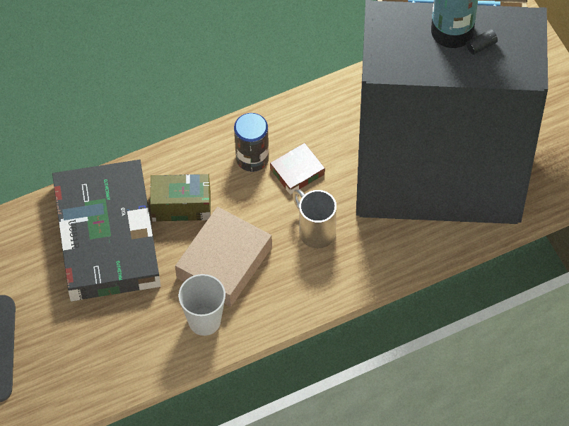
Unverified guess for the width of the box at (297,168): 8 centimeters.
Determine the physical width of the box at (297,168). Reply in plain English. Looks like 9 centimeters.
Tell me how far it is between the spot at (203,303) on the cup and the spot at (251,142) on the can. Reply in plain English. ~33 centimeters
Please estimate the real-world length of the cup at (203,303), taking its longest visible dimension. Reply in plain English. It's about 12 centimeters long.
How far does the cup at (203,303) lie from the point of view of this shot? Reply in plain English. It's about 363 centimeters away.
